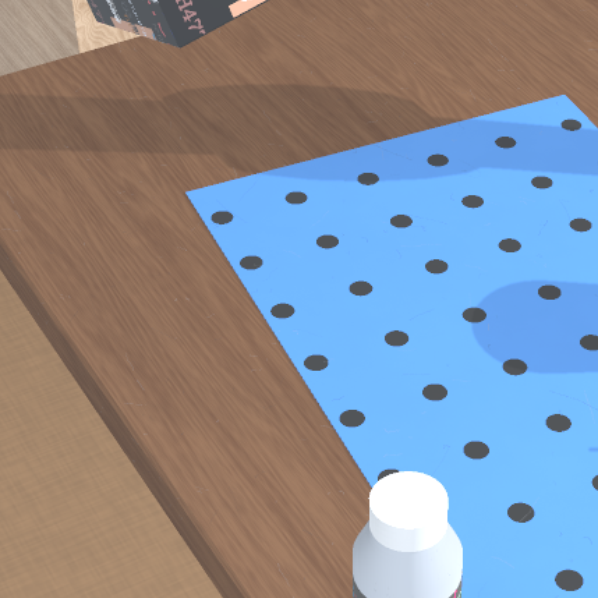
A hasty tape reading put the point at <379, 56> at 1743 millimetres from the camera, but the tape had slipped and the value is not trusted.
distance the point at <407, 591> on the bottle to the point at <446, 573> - 17 millimetres
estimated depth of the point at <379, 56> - 1050 millimetres
